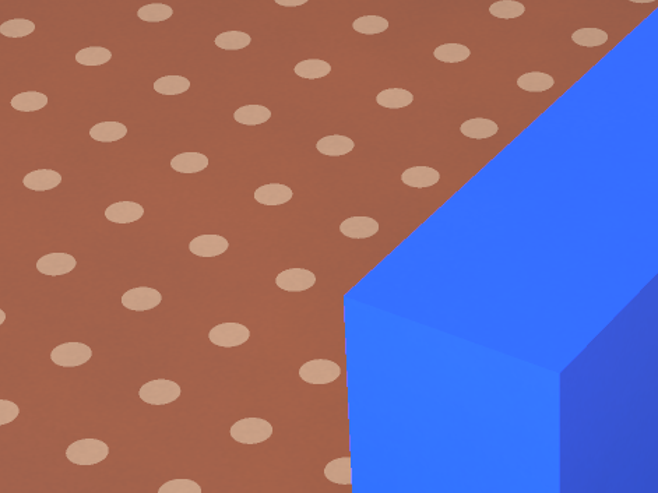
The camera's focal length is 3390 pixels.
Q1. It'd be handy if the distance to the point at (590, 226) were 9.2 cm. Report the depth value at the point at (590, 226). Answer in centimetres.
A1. 42.3 cm

